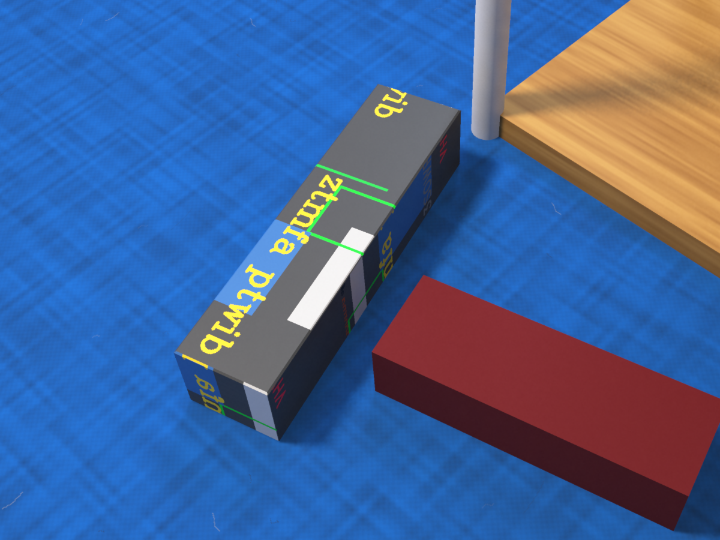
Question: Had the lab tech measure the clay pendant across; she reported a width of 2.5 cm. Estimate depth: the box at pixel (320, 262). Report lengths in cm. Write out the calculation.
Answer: Actual size ~ 5.7 cm
Opposite edges: (273, 221), (377, 289)
Apparent size = sqrt((377 - 273)**2 + (289 - 221)**2) = 124 px
Focal length ~ 1030 px
Depth = focal length * actual size / apparent size = 1030 * 5.7 / 124 = 47.3 cm
